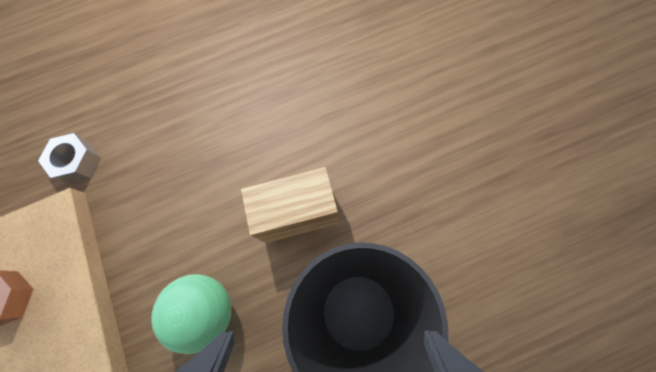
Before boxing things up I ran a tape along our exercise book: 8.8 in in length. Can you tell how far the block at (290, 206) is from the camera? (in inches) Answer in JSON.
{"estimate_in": 10.4}
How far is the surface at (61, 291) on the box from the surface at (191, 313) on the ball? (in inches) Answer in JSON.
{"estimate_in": 5.2}
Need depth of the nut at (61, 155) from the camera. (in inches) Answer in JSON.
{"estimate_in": 13.2}
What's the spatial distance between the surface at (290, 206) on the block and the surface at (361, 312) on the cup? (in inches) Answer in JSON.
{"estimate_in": 4.1}
